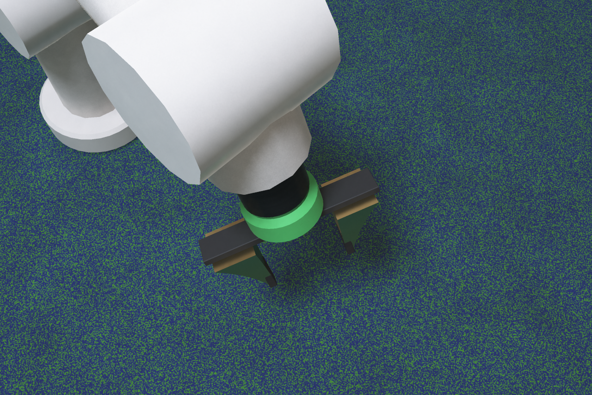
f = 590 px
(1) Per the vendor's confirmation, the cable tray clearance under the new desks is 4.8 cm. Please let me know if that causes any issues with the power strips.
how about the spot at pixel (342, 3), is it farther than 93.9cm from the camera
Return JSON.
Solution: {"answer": false}
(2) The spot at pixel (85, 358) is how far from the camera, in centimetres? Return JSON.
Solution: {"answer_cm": 55.7}
